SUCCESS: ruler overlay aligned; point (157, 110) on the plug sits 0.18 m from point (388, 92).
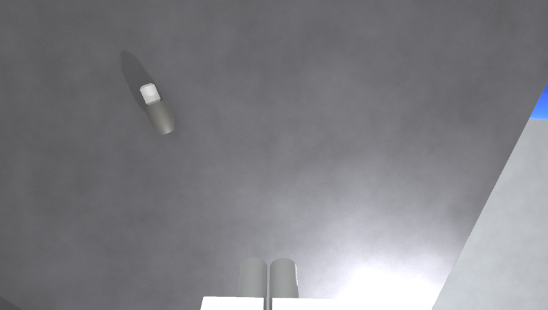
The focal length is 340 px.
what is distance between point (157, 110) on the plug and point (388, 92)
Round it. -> 0.18 m
